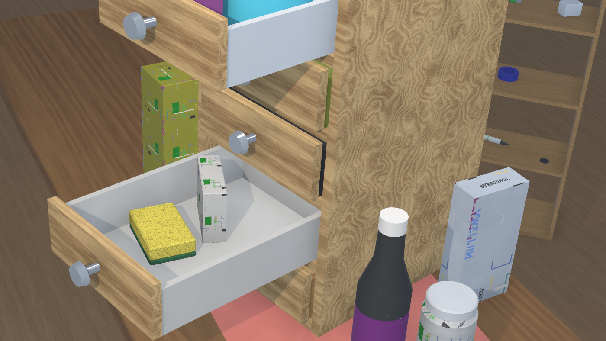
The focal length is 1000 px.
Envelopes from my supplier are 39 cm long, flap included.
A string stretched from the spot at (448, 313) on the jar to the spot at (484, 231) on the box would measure 18.7 cm.
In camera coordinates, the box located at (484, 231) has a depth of 122.6 cm.
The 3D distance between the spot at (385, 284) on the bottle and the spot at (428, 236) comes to 25.5 cm.
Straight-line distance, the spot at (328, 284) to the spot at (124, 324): 25.7 cm.
